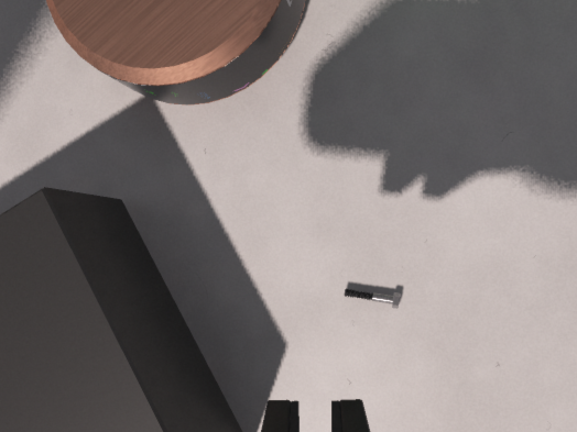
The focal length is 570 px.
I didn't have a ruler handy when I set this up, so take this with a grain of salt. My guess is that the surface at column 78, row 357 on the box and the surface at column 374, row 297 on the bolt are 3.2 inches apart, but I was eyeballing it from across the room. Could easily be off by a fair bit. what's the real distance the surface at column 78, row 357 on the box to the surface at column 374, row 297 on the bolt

My estimate is 3.7 inches.

